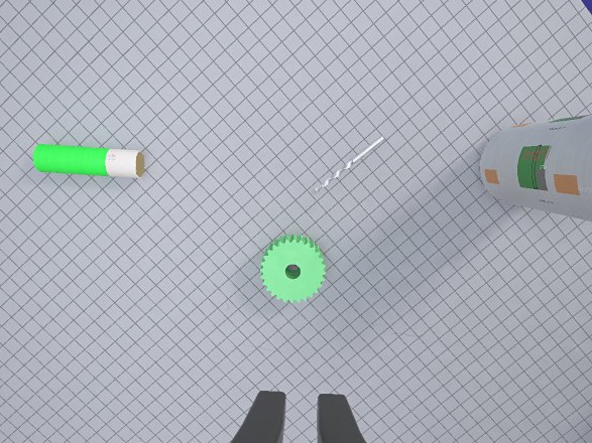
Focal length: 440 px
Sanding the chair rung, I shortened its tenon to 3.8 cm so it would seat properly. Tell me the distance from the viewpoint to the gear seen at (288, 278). ~28.9 cm
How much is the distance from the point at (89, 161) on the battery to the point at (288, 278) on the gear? ~14.8 cm
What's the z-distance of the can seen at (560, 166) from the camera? ~20.5 cm
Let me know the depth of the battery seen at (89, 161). ~28.2 cm
